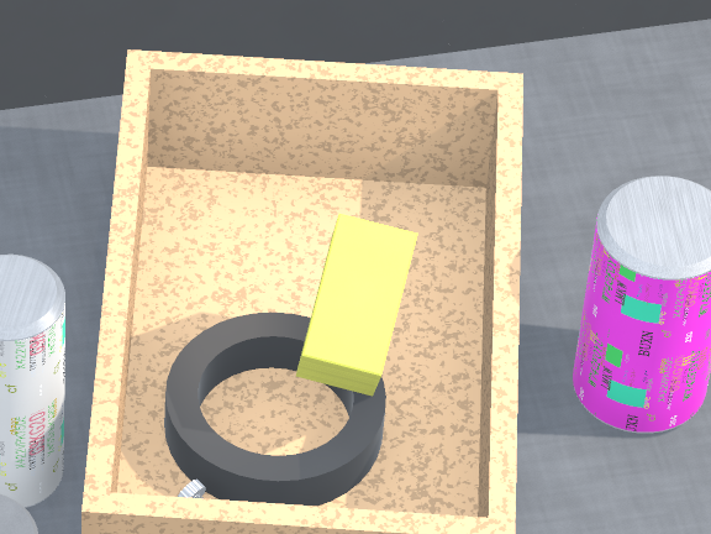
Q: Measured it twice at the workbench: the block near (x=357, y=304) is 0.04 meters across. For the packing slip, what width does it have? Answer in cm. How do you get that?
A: Actual span = 4.0 cm (given)
Answer: 4.0 cm
